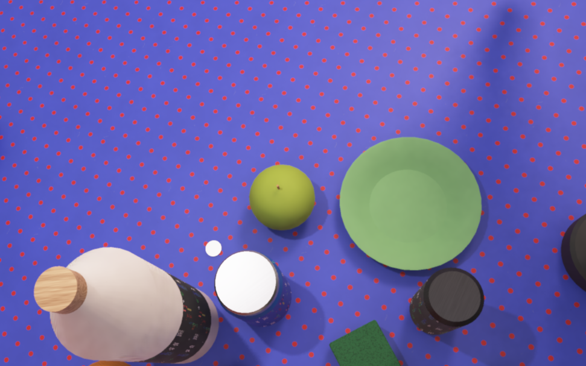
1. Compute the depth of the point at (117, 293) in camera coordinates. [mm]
Around 417 millimetres.
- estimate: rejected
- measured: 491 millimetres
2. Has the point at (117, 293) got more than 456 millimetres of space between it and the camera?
Yes.
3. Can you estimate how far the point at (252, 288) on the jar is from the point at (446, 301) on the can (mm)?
Around 211 millimetres.
